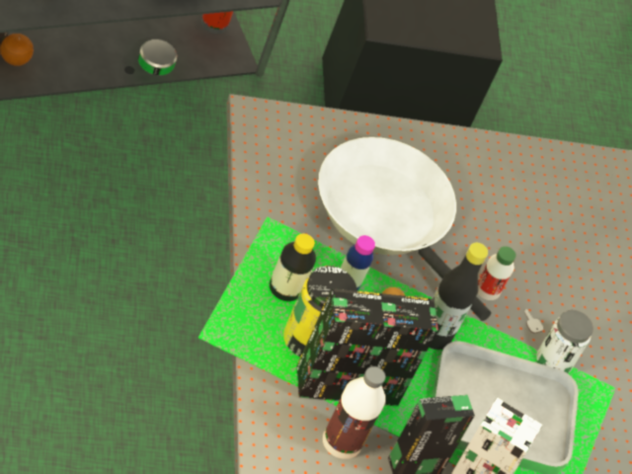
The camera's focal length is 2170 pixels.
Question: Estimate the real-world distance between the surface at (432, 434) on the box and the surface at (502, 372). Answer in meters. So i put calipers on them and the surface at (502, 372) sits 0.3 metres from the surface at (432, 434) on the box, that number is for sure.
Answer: 0.3

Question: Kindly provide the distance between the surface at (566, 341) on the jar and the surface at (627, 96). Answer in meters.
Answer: 1.9

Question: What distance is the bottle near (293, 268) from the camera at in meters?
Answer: 3.39

